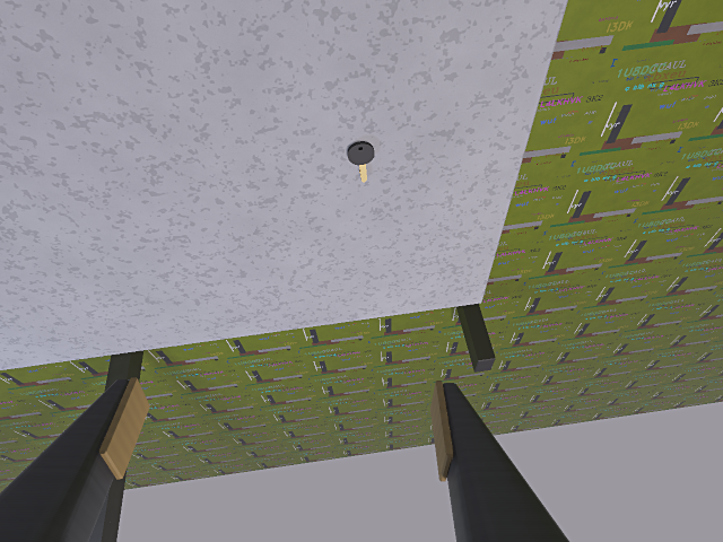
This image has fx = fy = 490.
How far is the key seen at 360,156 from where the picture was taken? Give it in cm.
42.8 cm
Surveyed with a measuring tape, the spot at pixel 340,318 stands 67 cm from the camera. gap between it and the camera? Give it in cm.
67 cm
